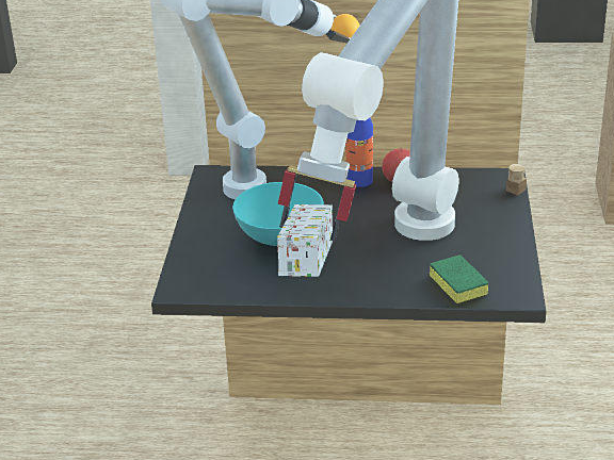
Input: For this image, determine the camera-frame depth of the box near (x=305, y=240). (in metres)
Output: ~2.01 metres
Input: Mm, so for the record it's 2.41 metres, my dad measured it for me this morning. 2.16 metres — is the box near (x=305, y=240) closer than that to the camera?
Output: no
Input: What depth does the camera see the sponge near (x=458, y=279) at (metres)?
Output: ~2.75 metres
